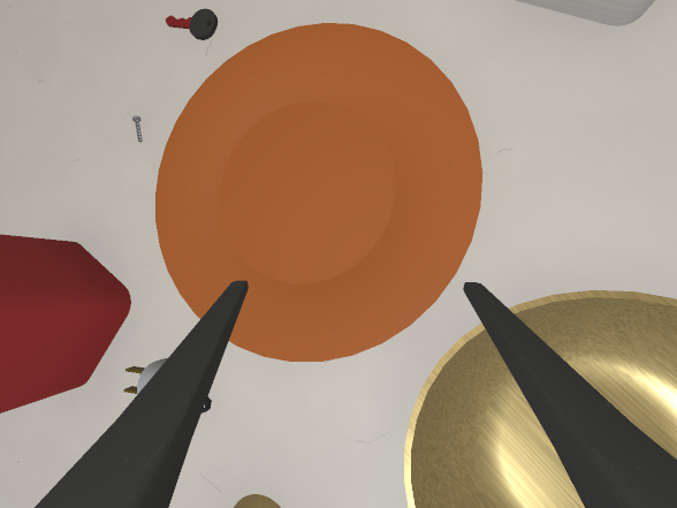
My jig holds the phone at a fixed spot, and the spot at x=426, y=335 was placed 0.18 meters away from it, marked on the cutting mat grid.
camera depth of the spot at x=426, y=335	0.18 meters
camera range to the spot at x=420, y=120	0.177 meters
